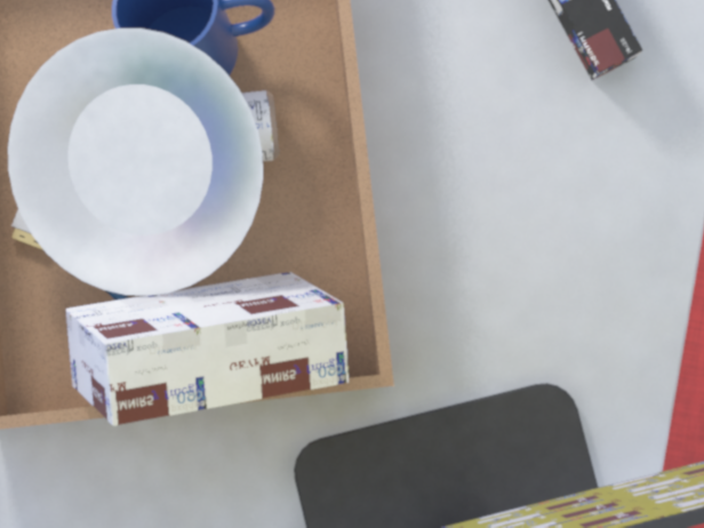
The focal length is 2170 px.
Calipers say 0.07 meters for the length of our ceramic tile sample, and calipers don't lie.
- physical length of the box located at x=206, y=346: 0.2 meters
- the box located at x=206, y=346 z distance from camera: 1.51 meters
